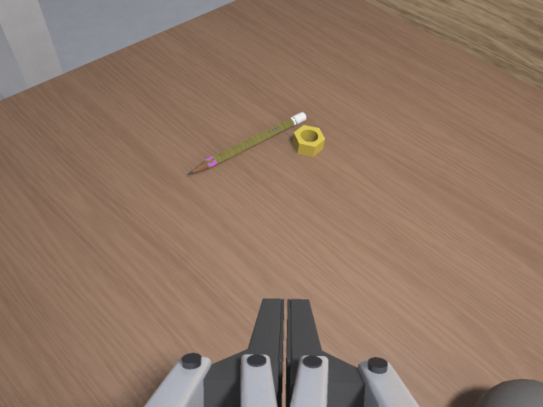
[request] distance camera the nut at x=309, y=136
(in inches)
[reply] 16.5 inches, roughly.
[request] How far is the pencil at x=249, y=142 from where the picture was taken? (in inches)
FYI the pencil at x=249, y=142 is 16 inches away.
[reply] It's 16 inches, as stated.
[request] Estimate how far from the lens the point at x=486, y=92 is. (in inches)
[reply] It's 19.5 inches away.
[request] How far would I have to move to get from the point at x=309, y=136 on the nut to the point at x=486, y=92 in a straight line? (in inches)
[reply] 9.1 inches
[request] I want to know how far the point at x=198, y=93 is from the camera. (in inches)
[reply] 18 inches from the camera.
